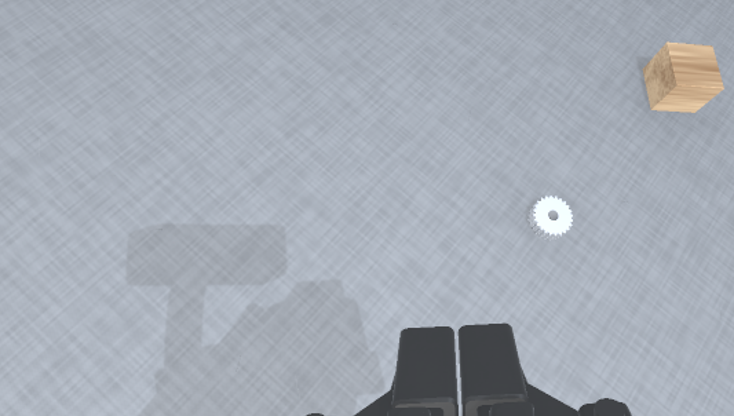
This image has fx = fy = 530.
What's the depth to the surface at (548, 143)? 13.1 inches
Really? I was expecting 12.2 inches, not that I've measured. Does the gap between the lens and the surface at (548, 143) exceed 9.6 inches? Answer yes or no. yes
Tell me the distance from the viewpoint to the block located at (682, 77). 12.3 inches
